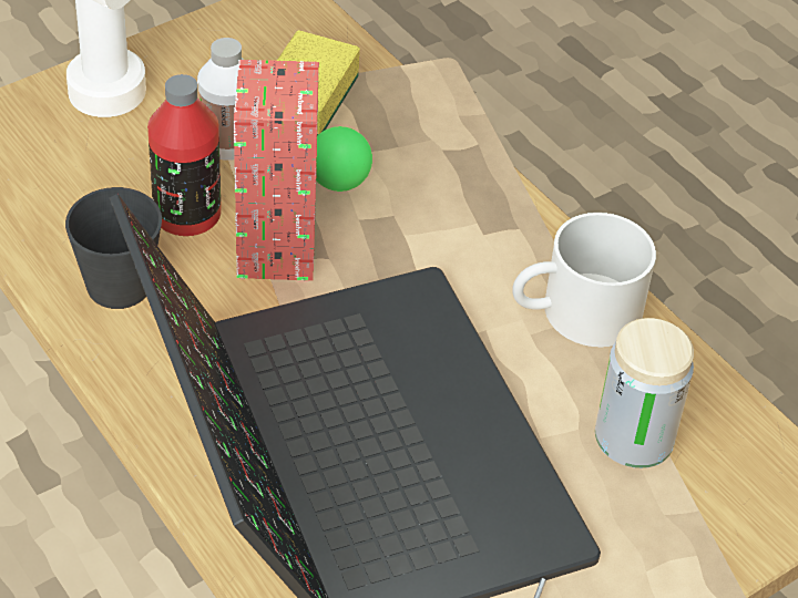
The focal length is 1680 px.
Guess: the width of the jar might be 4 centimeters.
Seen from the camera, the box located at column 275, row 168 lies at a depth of 148 centimeters.
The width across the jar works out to 6 centimeters.
